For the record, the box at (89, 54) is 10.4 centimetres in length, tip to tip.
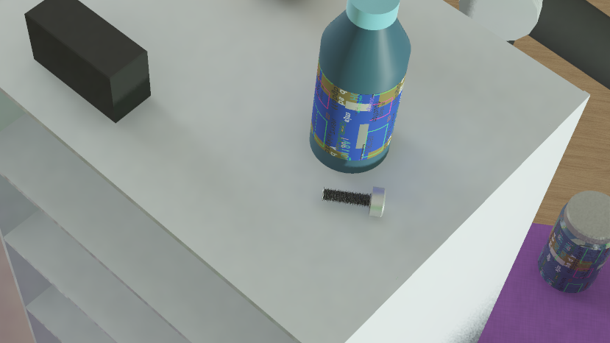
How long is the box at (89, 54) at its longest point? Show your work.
Physical size ≈ 10.4 cm (from the question)
No estimate is needed, so the answer is 10.4 cm.
